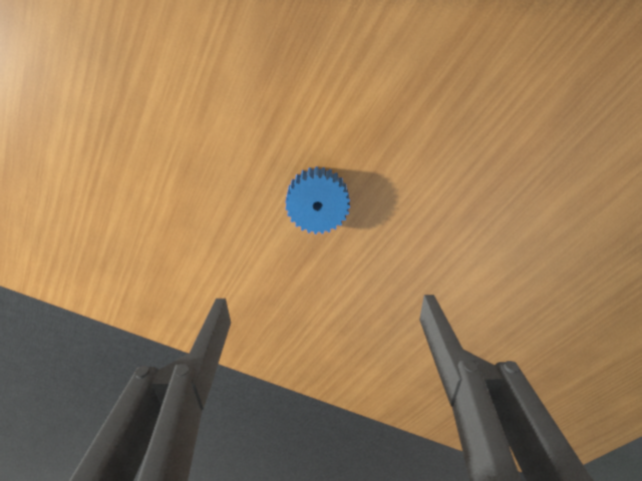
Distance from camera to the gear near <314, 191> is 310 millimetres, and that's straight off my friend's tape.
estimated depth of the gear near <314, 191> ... 310 millimetres.
